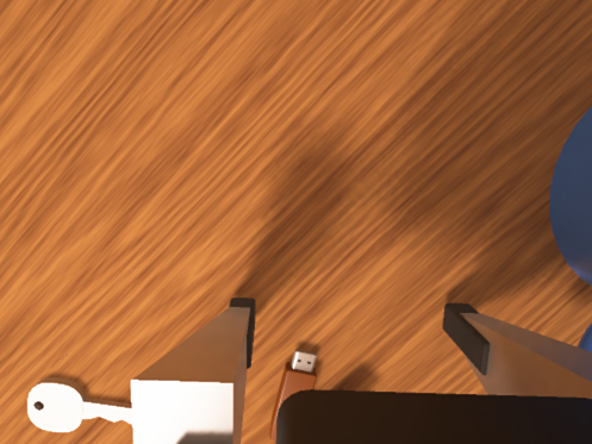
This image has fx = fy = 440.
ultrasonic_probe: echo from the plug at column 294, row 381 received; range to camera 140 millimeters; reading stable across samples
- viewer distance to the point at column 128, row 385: 143 millimeters
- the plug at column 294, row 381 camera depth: 140 millimeters
